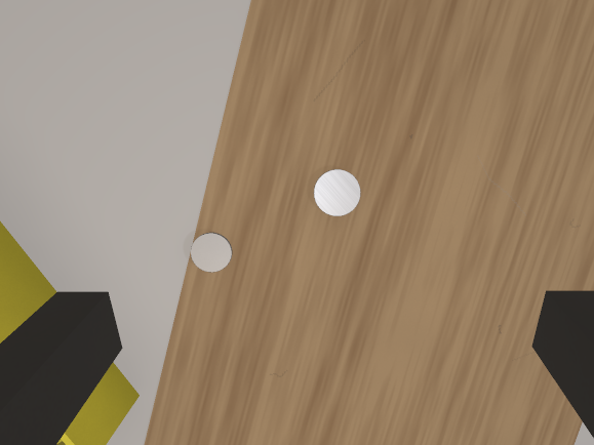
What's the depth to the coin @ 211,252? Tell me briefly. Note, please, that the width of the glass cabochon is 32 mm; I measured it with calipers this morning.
Around 200 mm.

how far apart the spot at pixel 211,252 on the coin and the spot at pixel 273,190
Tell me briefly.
Around 42 mm, point to point.

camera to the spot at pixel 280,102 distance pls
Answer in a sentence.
The camera is 191 mm from the spot at pixel 280,102.

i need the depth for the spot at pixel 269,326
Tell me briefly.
Roughly 208 mm.

